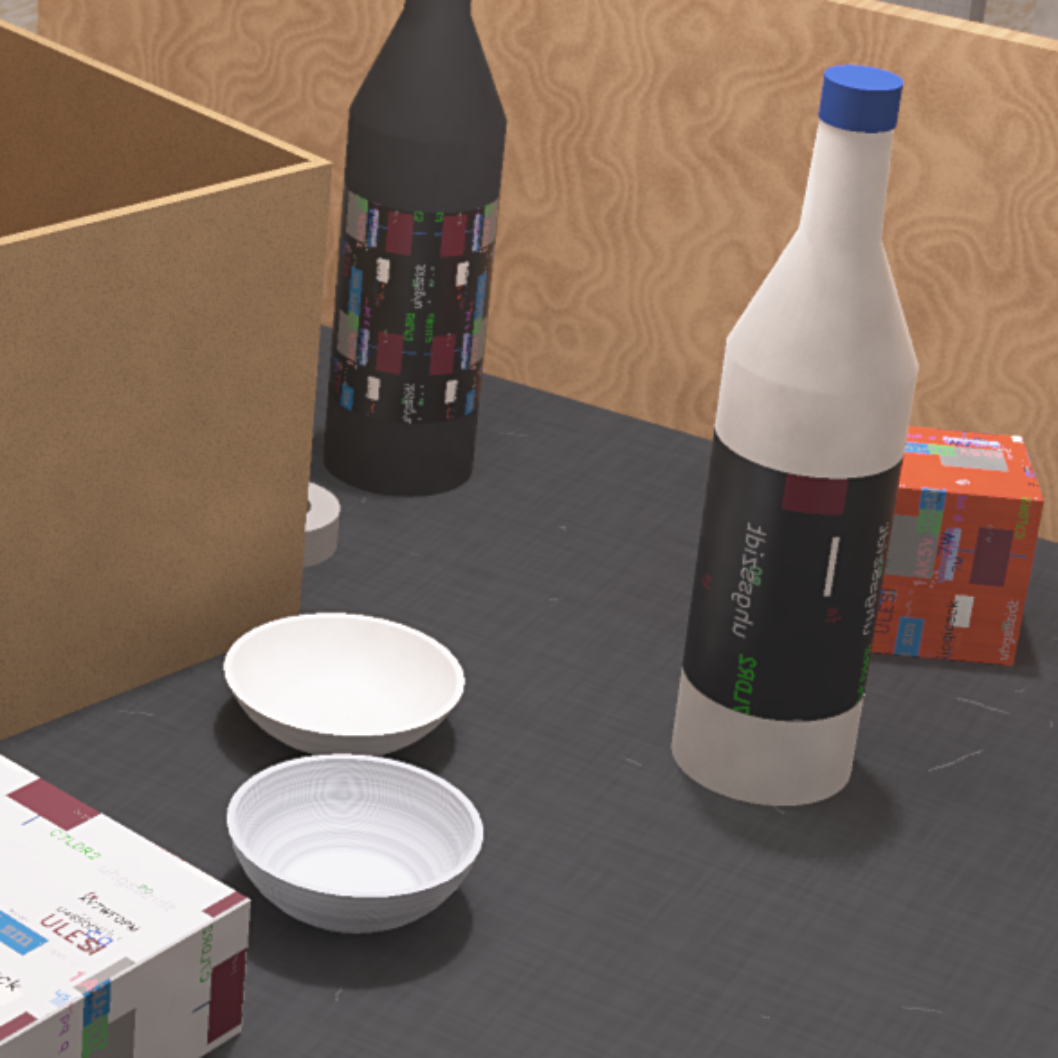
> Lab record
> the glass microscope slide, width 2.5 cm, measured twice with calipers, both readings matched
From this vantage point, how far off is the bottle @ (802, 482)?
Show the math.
True size ≈ 30.6 cm
Opposite edges: (758, 803), (863, 66)
Size in pixels = √((863 − 758)² + (803 − 66)²) = 744 px
Focal length ≈ 2840 px
Distance from the camera = focal length × true size ÷ size in pixels = 2840 × 30.6 ÷ 744 = 116.8 cm
